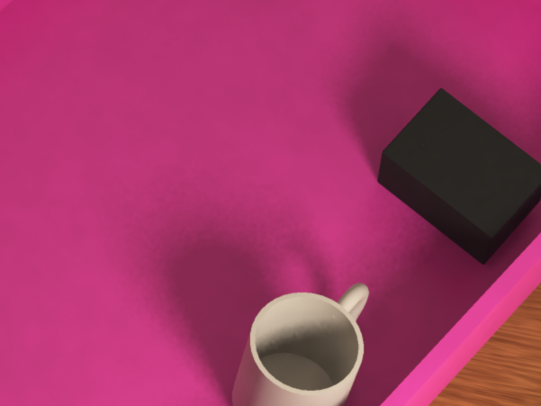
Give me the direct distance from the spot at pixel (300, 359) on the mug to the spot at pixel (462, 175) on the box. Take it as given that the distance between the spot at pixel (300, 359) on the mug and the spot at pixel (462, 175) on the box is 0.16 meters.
0.16 meters

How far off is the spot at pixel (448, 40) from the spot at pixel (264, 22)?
0.13 meters

